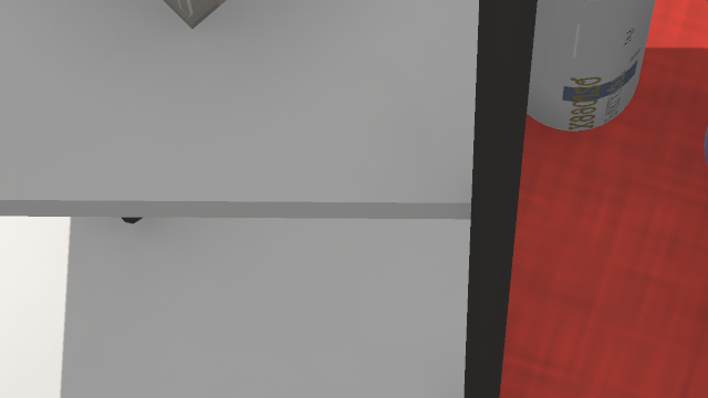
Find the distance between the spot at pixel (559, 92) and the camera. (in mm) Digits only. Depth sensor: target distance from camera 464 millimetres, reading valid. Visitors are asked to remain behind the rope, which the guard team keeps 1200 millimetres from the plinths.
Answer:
464
